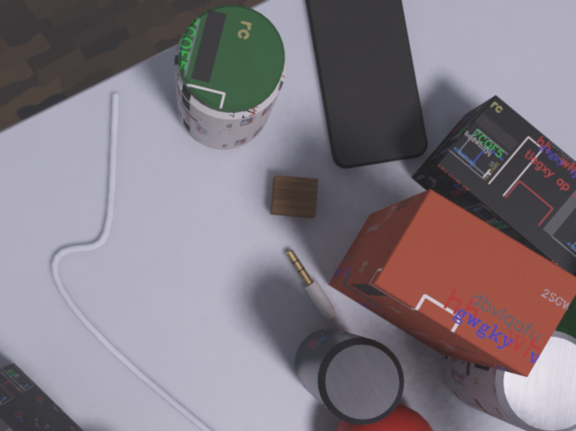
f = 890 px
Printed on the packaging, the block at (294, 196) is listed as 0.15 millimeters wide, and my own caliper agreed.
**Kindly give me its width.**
I think there's been a mix-up: it looks like 34 millimeters, not 0.15 millimeters.

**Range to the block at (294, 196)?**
Approx. 669 millimeters

